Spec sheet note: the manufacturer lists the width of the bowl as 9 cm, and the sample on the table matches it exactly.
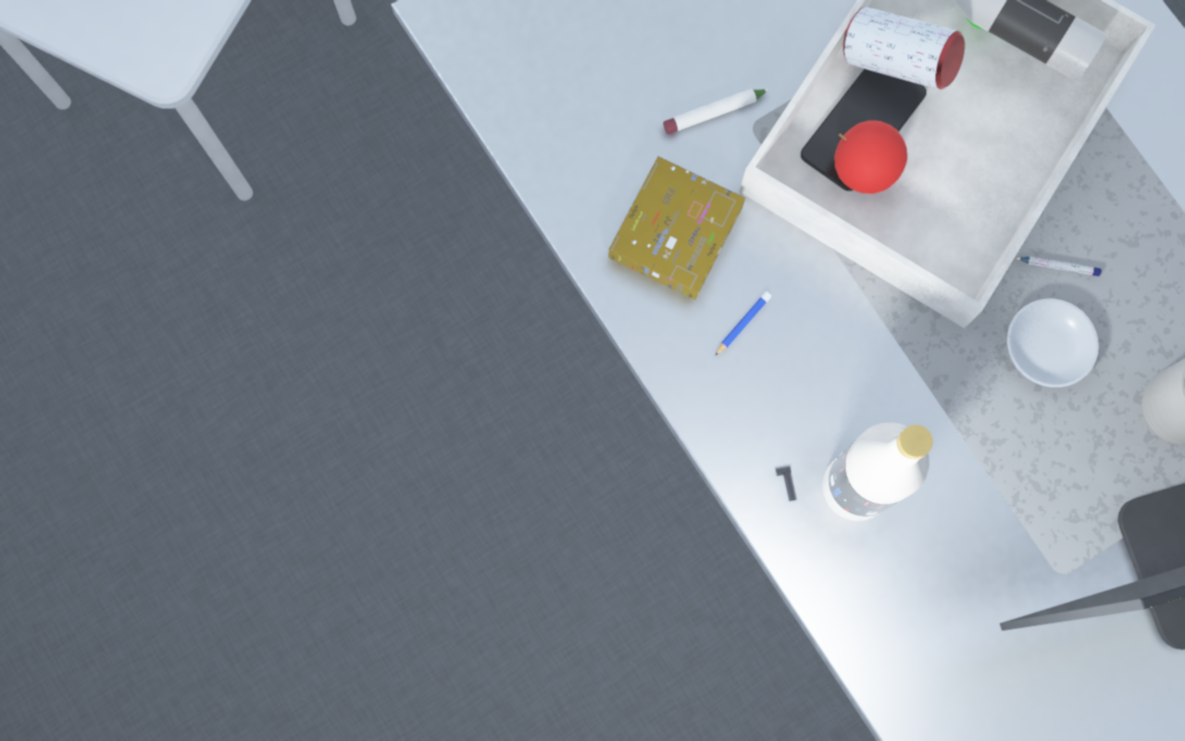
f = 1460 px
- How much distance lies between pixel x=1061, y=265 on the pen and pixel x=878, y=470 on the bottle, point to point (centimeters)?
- about 39 cm
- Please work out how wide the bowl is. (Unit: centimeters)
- 9 cm
